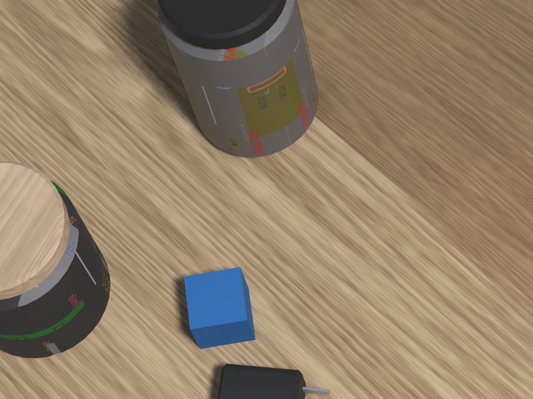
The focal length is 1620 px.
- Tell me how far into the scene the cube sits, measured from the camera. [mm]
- It's roughly 901 millimetres from the lens.
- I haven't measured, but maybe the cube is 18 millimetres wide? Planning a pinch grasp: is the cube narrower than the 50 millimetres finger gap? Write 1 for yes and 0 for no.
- 1
